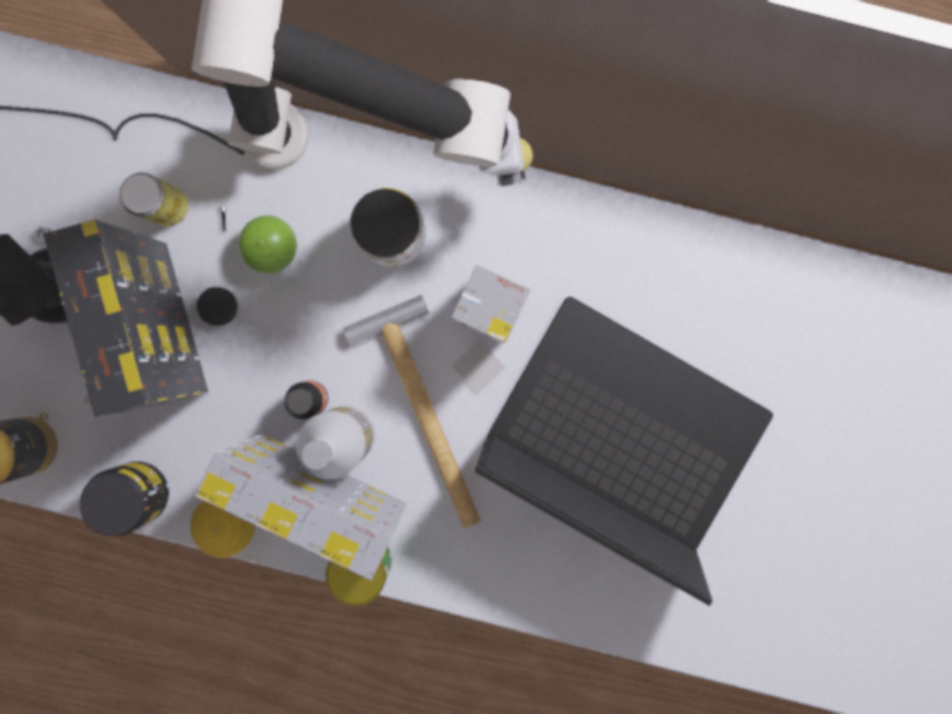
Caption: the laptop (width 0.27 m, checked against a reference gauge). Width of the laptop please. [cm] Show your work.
Actual span ≈ 27.0 cm (given)
There's nothing to calculate: the width is 27.0 cm.
